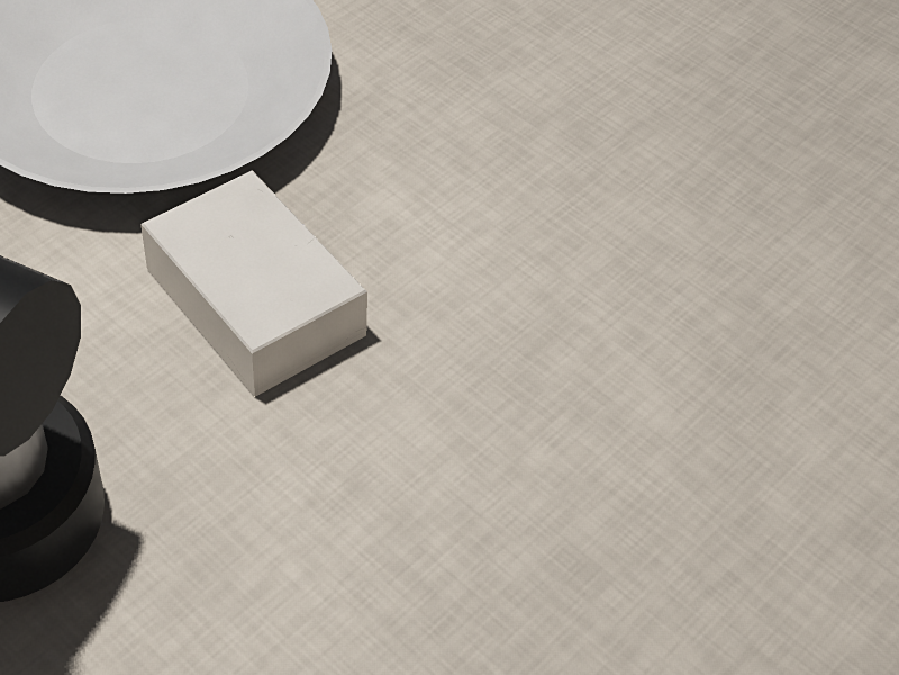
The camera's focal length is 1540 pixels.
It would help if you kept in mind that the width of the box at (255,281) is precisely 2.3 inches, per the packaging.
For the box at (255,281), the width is 2.3 inches.
